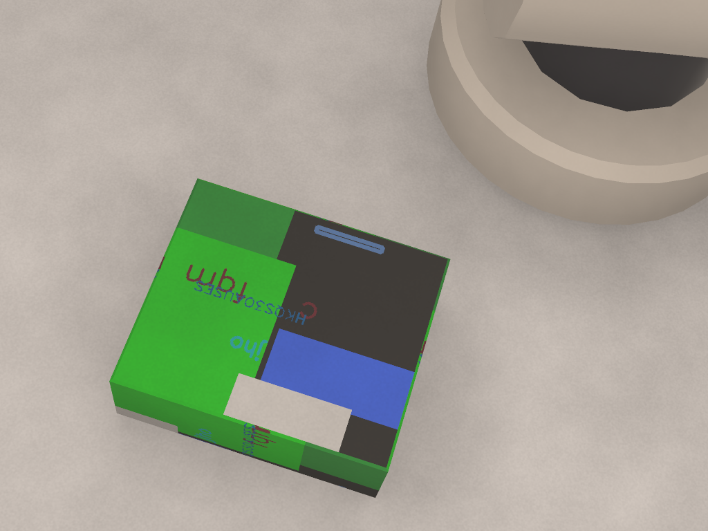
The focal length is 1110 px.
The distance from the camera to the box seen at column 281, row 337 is 314 millimetres.
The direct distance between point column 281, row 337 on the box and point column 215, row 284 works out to 25 millimetres.
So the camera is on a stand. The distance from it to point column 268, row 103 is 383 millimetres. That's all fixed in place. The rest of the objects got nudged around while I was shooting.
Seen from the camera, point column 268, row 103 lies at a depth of 383 millimetres.
